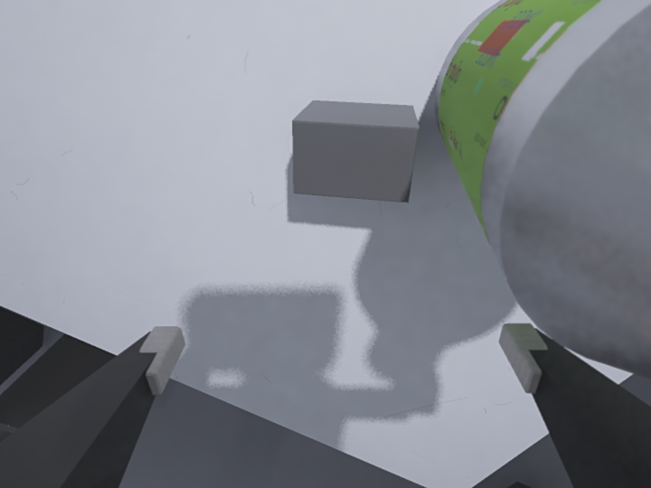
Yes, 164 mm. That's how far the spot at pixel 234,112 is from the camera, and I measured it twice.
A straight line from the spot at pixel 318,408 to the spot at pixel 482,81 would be 226 mm long.
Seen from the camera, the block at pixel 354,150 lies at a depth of 125 mm.
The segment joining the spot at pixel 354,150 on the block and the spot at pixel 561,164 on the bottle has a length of 80 mm.
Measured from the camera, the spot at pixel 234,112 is 164 mm away.
